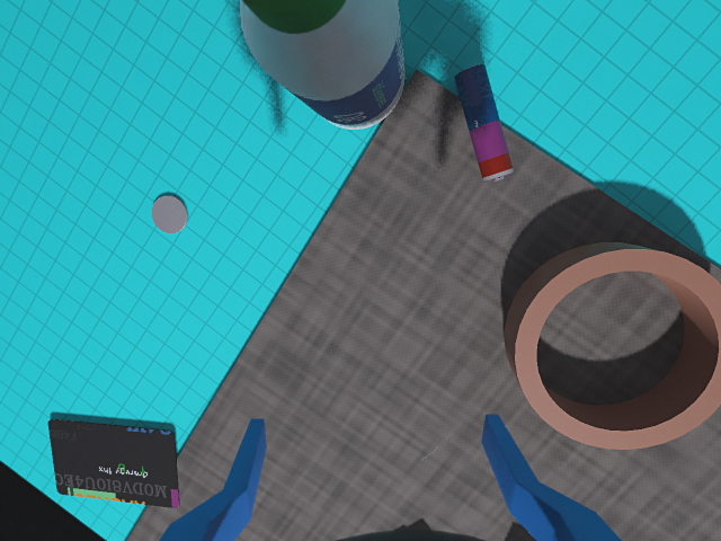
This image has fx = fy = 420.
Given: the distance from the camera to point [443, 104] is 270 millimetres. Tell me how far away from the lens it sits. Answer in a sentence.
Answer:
The stated value is 270 millimetres.
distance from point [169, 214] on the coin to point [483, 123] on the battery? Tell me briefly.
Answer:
Straight line: 229 millimetres.
